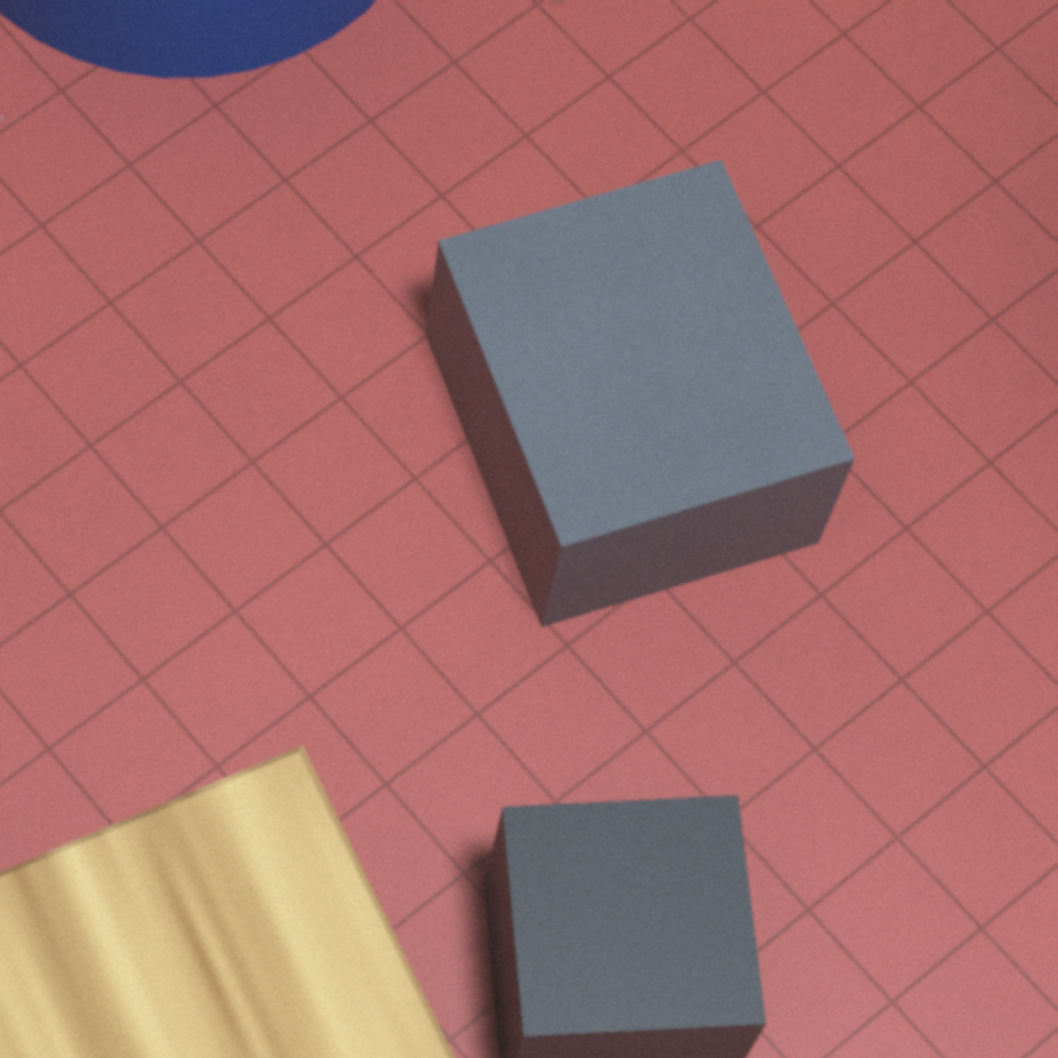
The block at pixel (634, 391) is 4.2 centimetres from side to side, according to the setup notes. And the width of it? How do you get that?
True size = 4.2 cm (given)
Answer: 4.2 cm
